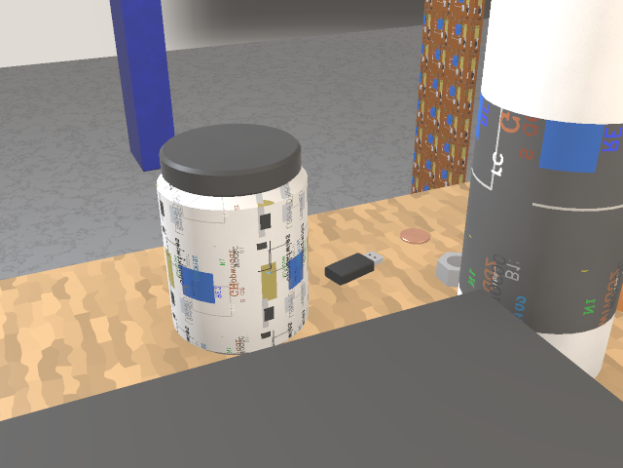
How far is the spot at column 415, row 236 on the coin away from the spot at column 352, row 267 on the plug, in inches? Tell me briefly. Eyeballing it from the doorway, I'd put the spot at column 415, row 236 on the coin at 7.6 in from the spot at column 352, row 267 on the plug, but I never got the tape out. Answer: Somewhere around 3.1 in.
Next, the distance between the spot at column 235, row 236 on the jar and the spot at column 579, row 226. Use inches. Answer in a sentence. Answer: My estimate is 6.8 in.
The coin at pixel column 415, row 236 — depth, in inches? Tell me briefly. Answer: Maybe 20.9 in.
